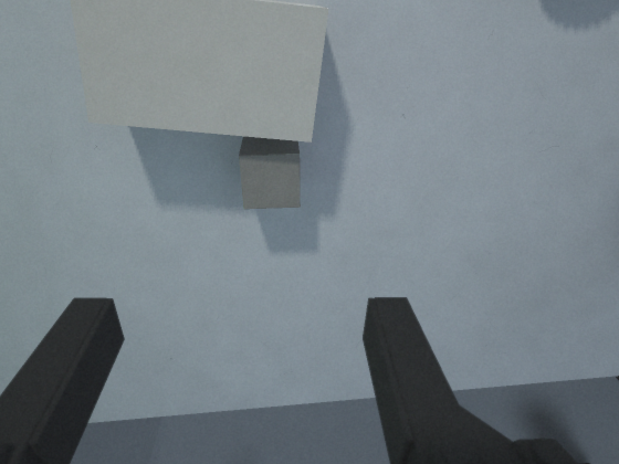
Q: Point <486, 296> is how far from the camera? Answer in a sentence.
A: The depth of point <486, 296> is 314 millimetres.
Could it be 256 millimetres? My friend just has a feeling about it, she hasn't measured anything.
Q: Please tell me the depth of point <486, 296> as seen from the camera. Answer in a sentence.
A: Point <486, 296> is at a depth of 314 millimetres.
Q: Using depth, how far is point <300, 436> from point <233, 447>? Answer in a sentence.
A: Going straight from point <300, 436> to point <233, 447> covers 249 millimetres.
